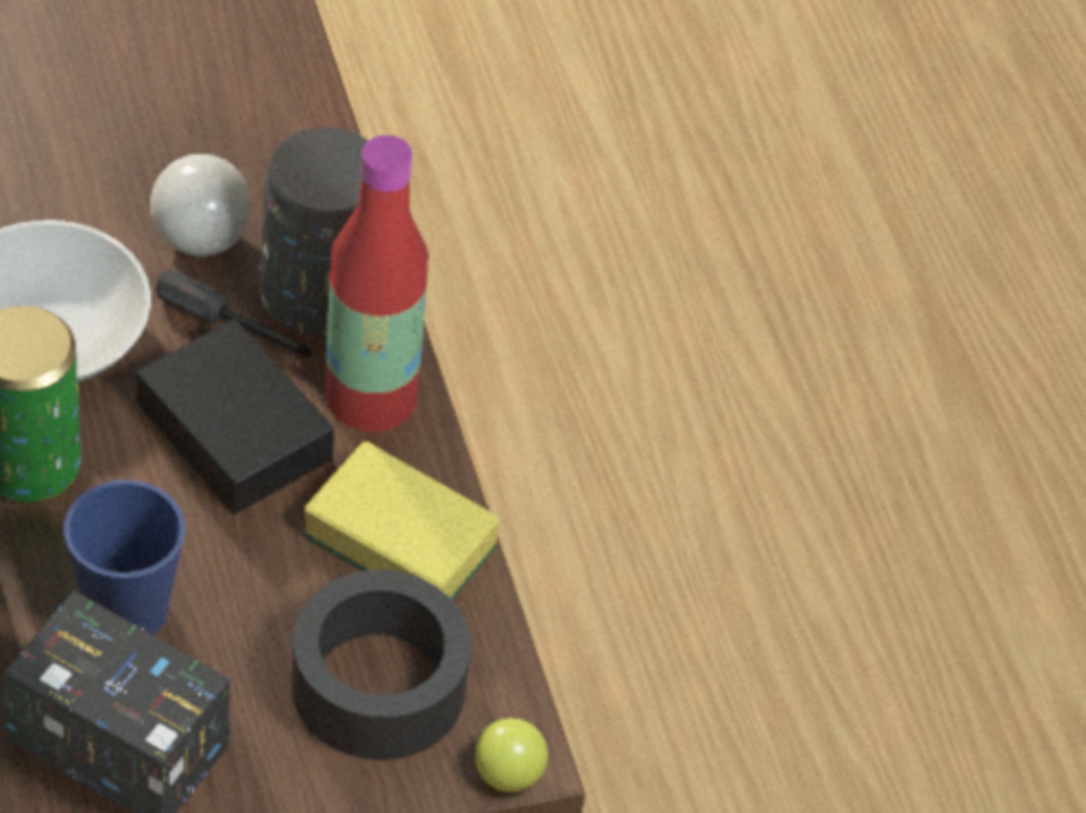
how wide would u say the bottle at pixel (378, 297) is 0.06 m
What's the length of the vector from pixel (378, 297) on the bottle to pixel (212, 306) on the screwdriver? 0.17 m
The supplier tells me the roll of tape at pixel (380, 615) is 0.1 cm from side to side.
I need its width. 0.1 cm can't be right. It looks like about 0.1 m.
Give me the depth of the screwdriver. 2.34 m
